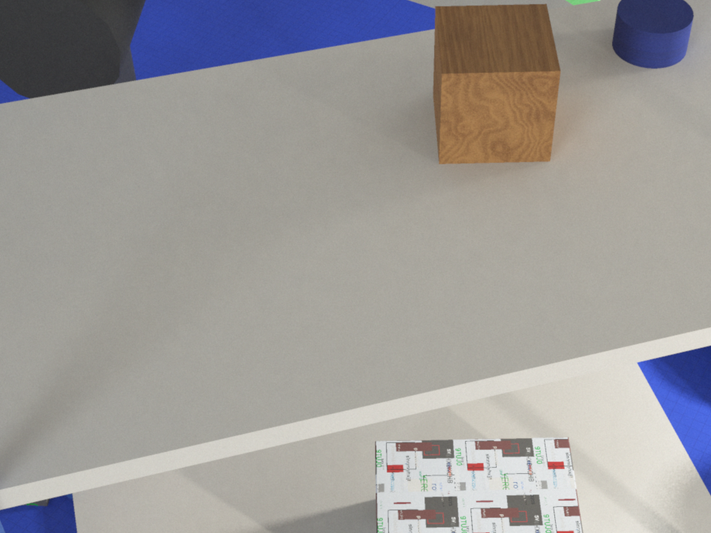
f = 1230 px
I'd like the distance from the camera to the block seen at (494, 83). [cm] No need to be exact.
55

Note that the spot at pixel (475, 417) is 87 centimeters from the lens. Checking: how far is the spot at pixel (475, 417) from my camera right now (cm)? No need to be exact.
87

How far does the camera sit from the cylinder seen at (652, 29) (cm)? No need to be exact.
61

